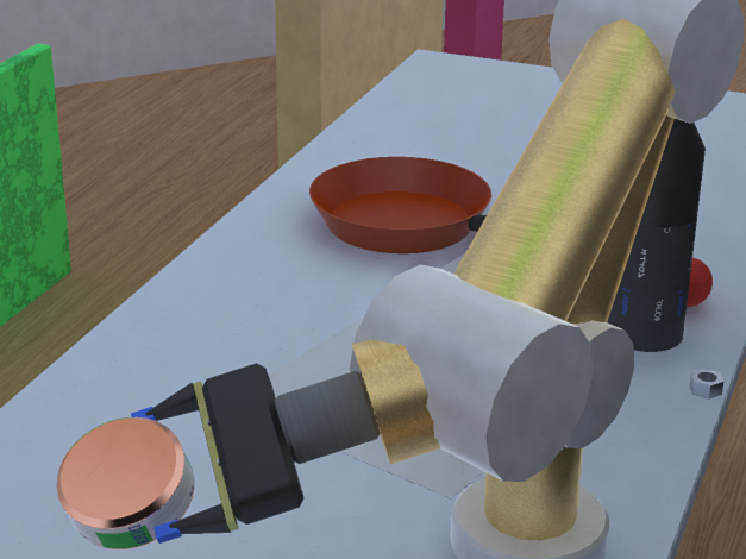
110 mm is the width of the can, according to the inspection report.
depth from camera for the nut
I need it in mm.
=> 2170 mm.
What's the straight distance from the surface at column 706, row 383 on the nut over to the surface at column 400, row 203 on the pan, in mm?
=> 779 mm.
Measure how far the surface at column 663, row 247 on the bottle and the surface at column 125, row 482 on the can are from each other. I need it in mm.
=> 1127 mm.
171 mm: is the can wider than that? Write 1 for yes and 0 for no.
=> 0
